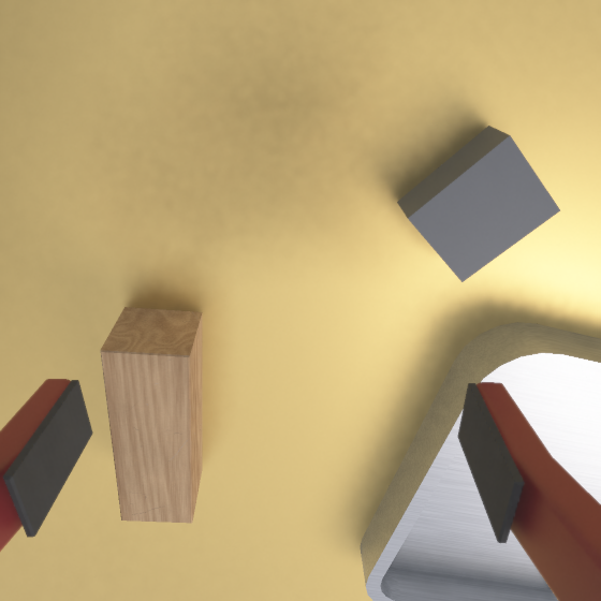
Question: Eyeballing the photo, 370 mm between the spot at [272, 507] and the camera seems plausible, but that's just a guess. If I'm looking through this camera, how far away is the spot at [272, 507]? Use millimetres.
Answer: 265

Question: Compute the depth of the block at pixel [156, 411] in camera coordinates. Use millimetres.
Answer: 188

